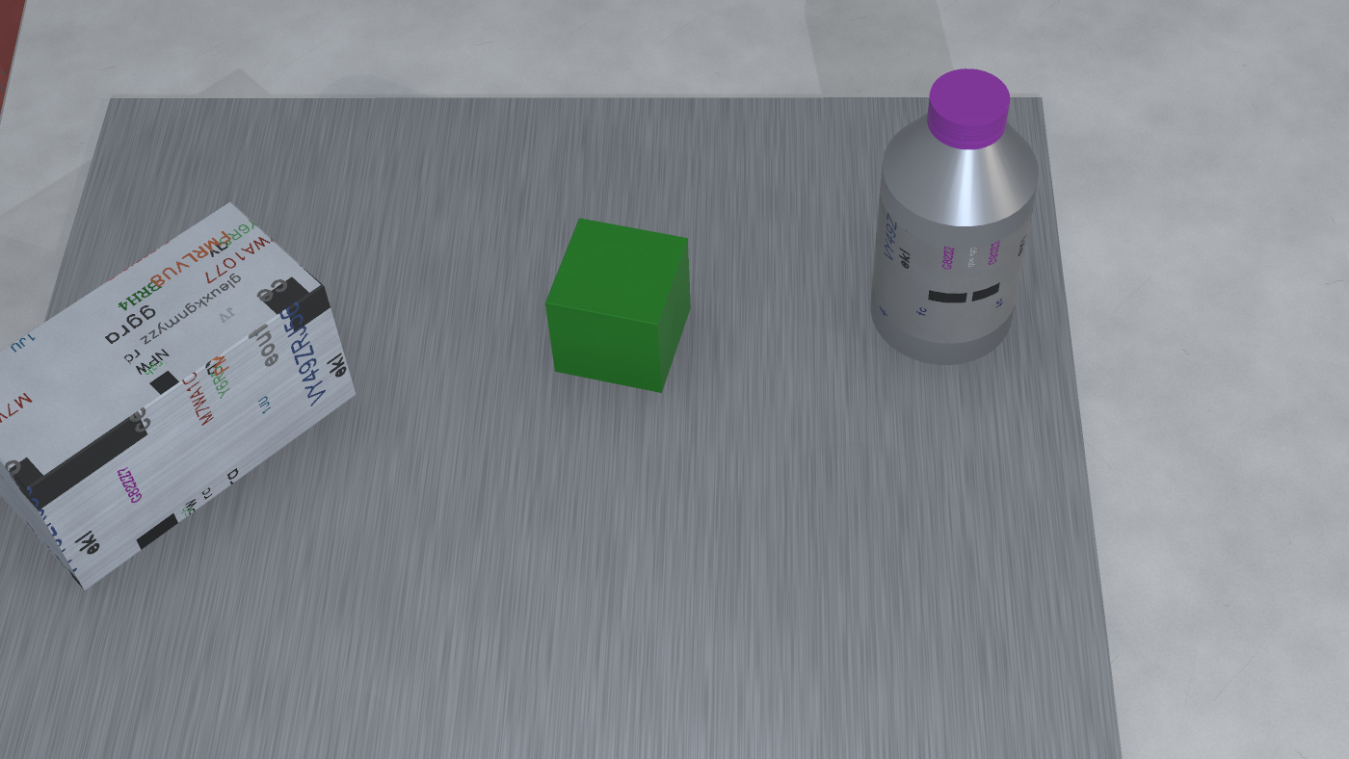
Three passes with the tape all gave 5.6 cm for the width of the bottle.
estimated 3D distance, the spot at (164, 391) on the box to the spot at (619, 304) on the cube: 17.1 cm
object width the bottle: 5.6 cm
